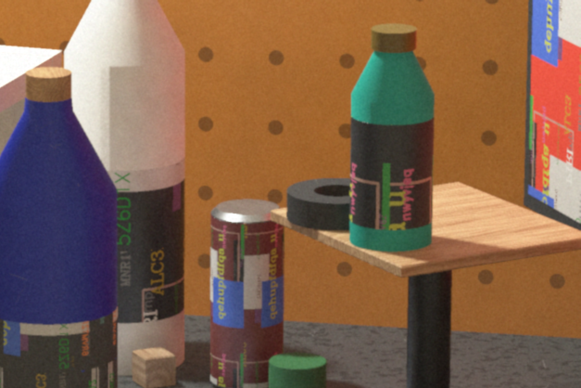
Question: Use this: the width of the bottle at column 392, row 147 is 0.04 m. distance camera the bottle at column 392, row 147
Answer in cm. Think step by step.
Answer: True span = 4.0 cm (your figure)
Edge pixels: (350, 136), (433, 138)
Span in the image = sqrt((433 - 350)**2 + (138 - 136)**2) = 83 px
Focal length ~ 4710 px
Depth = focal length * true span / span in the image = 4710 * 4.0 / 83 = 227.0 cm
